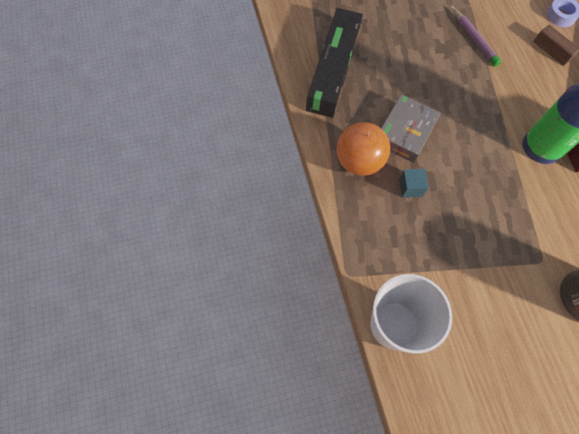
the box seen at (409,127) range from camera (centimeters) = 71
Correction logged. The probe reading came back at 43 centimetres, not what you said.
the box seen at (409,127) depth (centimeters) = 43
